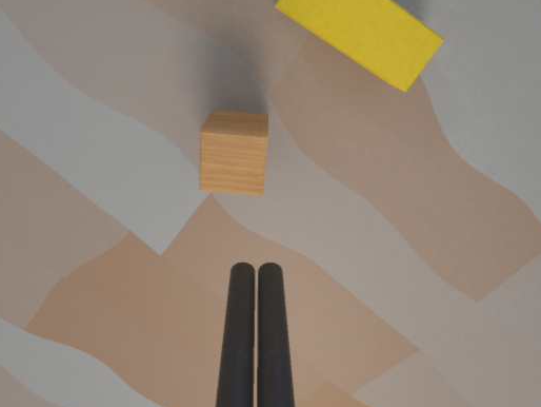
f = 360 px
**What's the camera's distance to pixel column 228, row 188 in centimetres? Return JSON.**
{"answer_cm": 16.4}

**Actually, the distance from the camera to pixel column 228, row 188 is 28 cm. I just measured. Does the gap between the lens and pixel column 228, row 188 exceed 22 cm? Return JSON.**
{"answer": true}

